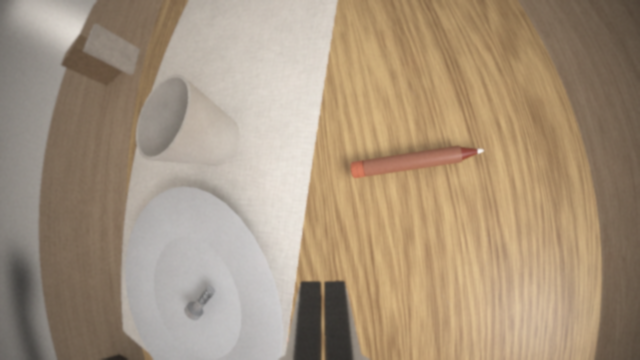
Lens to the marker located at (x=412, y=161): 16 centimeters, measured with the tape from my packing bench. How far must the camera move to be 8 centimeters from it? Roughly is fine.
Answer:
8 centimeters.
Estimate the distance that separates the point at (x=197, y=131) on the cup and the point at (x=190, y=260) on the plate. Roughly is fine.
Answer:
12 centimeters.
